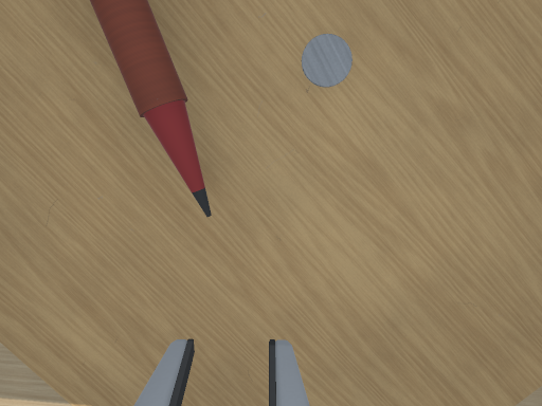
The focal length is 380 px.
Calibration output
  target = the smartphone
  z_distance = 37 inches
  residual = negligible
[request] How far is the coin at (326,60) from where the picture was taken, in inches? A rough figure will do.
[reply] 6
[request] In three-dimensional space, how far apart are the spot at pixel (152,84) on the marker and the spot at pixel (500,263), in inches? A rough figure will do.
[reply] 6
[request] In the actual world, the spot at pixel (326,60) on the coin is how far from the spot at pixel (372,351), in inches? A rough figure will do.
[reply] 5
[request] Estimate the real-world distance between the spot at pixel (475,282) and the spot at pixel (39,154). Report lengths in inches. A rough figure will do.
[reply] 7
